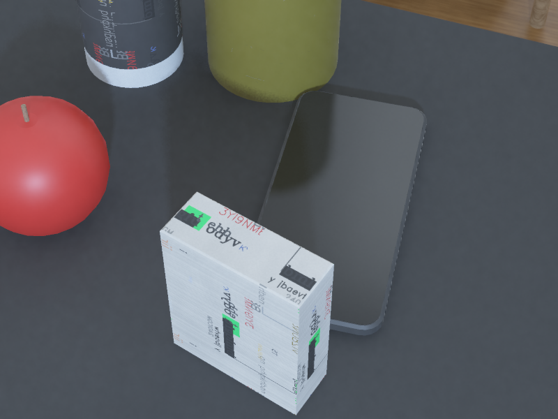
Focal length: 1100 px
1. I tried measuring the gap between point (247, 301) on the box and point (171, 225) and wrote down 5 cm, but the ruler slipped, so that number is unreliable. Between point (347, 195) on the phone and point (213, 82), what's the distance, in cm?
12.3 centimeters
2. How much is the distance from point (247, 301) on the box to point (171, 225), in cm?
4.7 centimeters
